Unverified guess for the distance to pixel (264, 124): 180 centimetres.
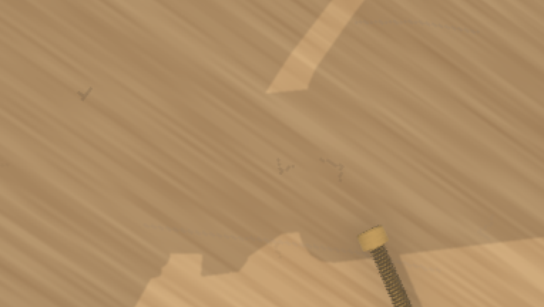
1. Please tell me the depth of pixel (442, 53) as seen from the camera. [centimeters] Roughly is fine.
18 centimetres
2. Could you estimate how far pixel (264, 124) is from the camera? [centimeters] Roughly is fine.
18 centimetres
